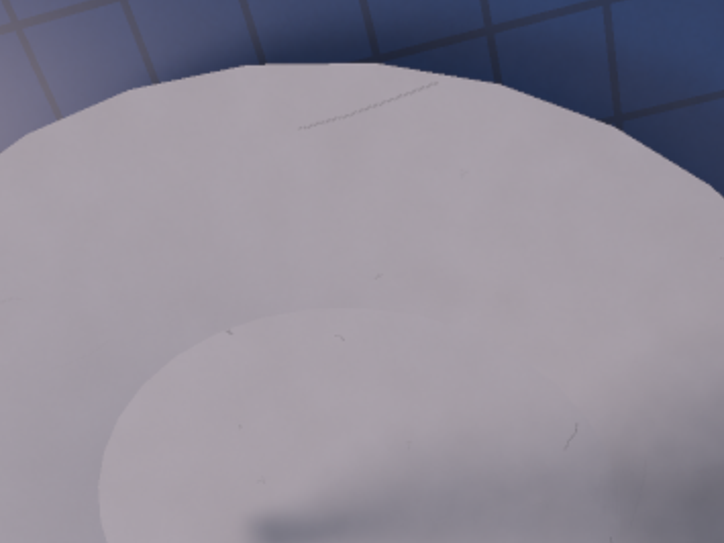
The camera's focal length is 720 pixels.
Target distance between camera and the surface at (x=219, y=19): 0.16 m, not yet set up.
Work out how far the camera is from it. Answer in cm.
10 centimetres
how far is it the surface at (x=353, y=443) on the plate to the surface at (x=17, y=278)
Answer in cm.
5.7 centimetres
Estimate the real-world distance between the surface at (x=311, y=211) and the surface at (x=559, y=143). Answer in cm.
3.3 centimetres
